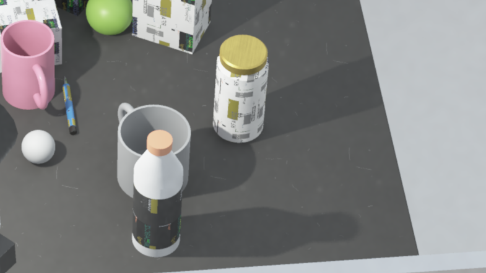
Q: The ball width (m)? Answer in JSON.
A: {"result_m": 0.04}
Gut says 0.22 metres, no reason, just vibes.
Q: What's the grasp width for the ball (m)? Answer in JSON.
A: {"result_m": 0.04}
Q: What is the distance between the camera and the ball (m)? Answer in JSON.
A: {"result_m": 2.85}
